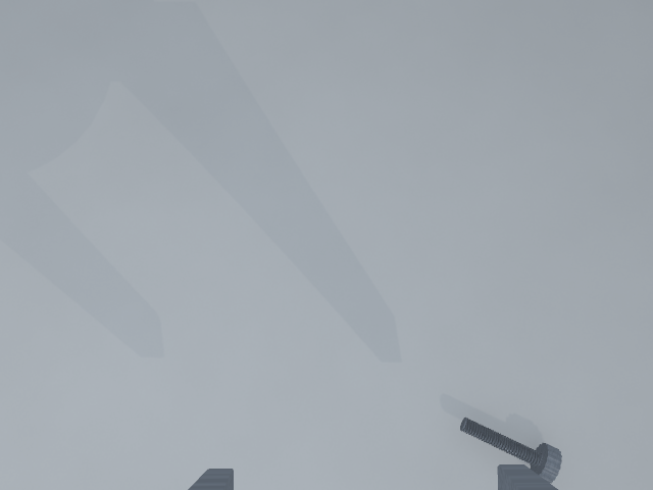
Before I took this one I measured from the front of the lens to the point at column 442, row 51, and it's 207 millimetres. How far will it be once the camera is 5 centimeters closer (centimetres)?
That comes to 15.7 centimeters.

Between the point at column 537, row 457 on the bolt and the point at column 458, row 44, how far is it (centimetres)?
It comes to 15.9 centimeters.

